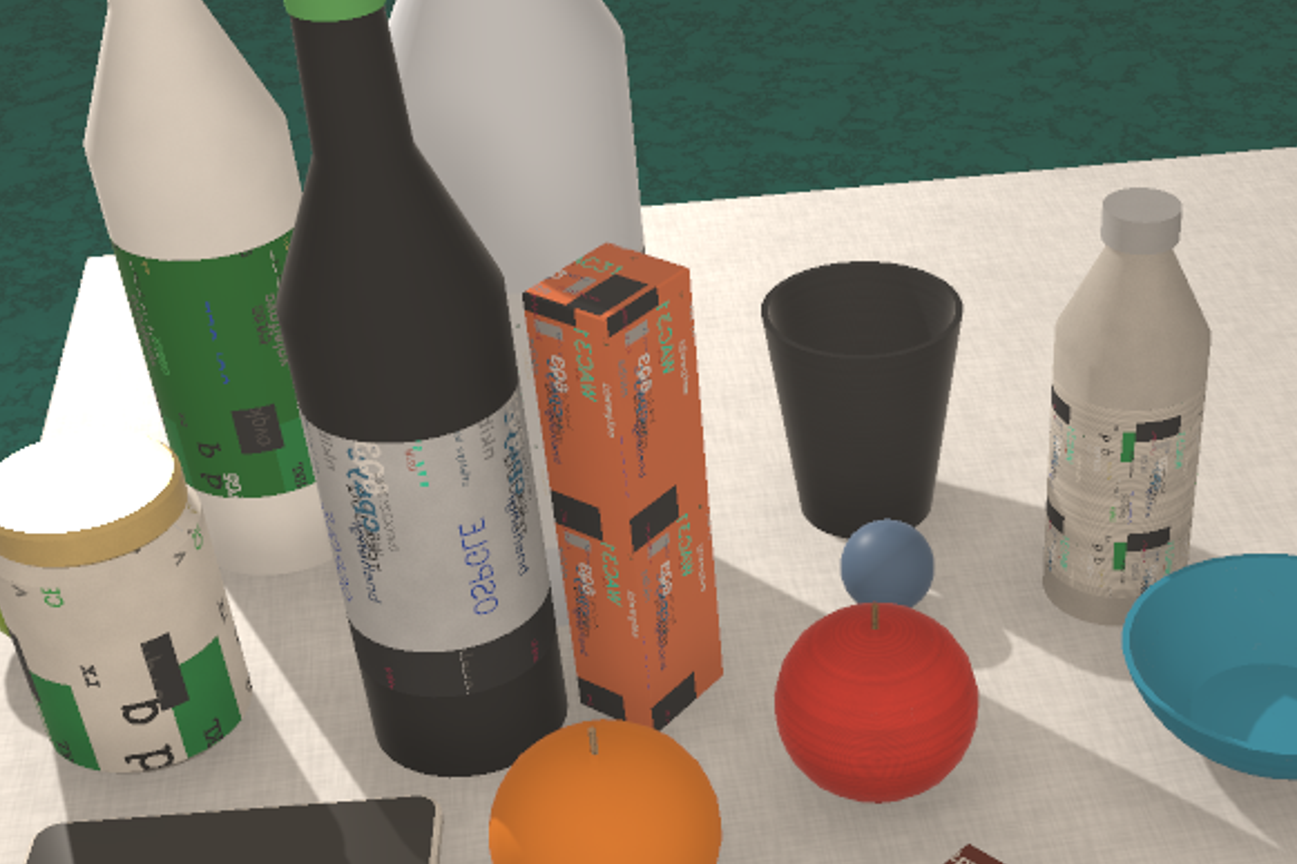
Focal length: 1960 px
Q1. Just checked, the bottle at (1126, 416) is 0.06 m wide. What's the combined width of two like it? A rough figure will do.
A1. 0.12 m.

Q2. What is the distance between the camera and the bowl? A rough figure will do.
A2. 0.82 m.

